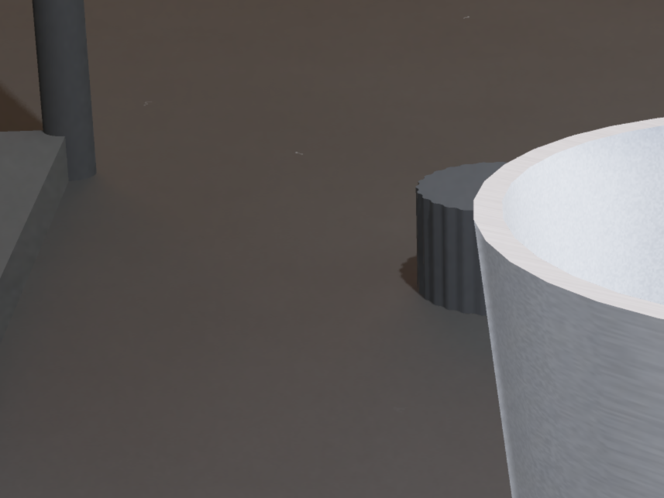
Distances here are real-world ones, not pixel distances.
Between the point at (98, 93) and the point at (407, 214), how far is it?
roughly 0.164 meters
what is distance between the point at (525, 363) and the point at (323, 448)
roughly 0.181 meters
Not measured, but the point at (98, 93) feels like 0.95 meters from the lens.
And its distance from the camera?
roughly 0.631 meters
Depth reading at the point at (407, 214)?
roughly 0.503 meters
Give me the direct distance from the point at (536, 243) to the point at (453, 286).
roughly 0.215 meters
